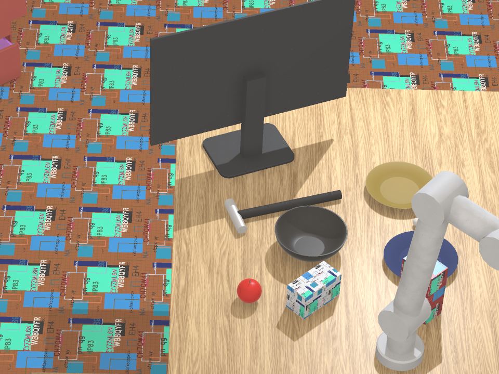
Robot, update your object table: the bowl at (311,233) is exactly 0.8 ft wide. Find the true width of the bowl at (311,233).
0.8 ft
